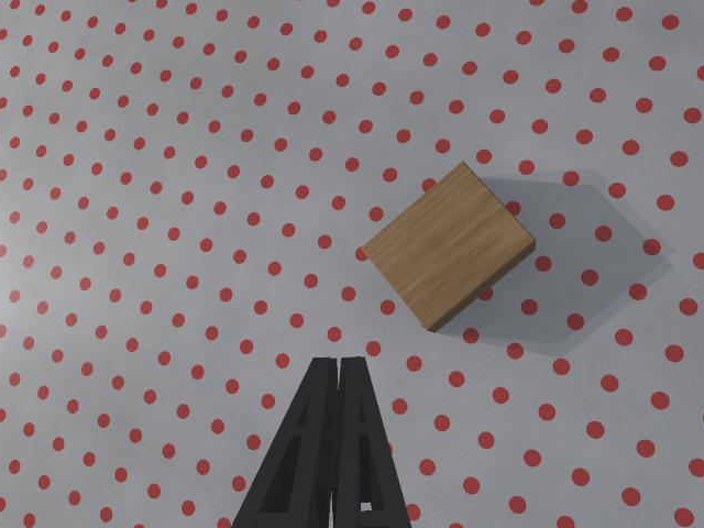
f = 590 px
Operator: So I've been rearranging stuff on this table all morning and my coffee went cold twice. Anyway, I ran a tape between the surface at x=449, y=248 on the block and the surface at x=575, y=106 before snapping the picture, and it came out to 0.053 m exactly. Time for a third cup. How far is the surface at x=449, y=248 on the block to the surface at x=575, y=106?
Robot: 0.053 m.
